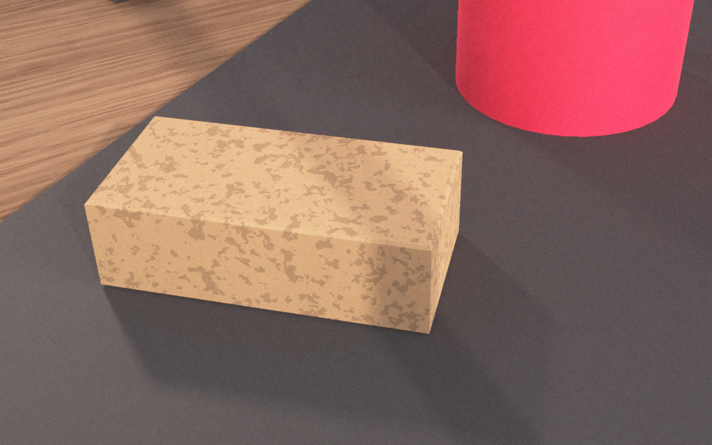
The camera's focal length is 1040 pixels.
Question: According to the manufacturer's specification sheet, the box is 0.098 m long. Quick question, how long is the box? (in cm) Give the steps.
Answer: Real span = 9.8 cm (given)
Answer: 9.8 cm
